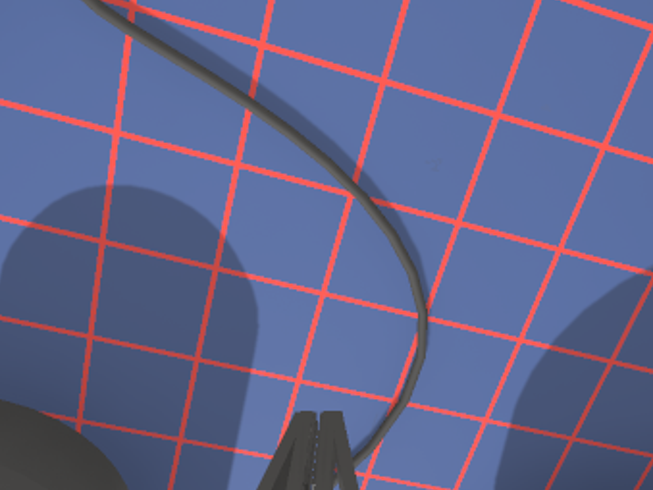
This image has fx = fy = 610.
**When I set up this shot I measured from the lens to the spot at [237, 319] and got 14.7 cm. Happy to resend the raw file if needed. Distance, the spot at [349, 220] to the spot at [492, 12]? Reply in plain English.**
I get 5.2 cm.

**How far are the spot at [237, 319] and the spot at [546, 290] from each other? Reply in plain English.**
It comes to 7.3 cm.

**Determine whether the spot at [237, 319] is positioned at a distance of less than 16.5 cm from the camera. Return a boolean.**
True

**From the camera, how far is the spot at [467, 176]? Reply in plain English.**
That's 13.2 cm.

